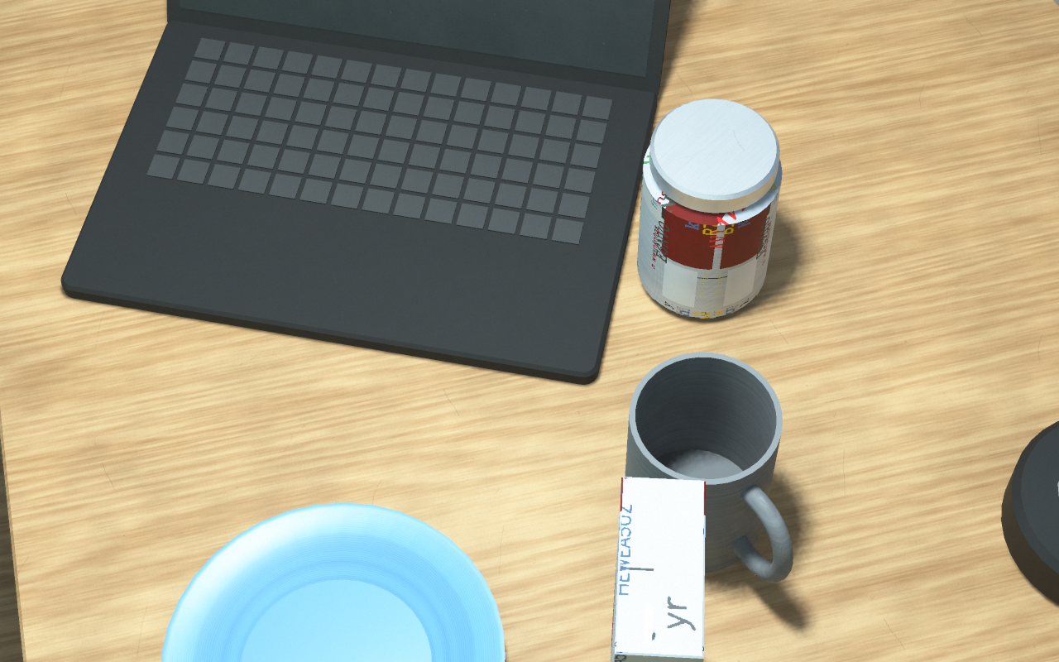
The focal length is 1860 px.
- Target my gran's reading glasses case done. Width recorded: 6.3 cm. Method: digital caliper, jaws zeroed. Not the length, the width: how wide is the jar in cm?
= 7
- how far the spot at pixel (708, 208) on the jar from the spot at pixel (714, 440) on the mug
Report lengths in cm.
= 13
